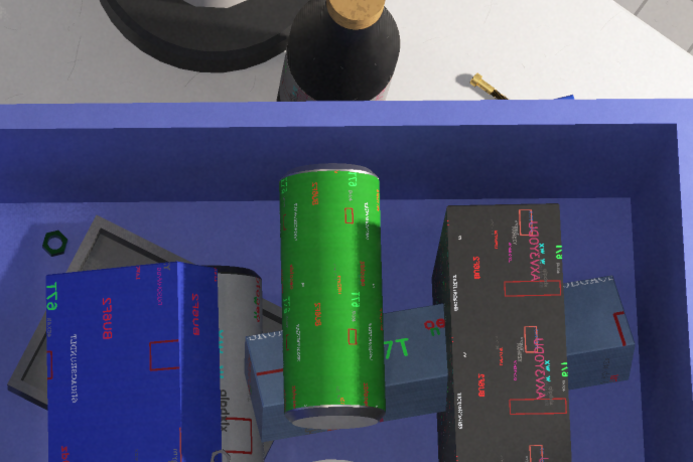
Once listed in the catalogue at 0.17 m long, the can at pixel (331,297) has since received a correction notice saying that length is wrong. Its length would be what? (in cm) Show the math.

Distance ~ 189.9 cm
Endpoints: (329, 163), (335, 428)
Size in pixels = sqrt((335 - 329)**2 + (428 - 163)**2) = 265 px
Focal length ~ 3630 px
True size = distance * size in pixels / focal length = 189.9 * 265 / 3630 = 13.9 cm
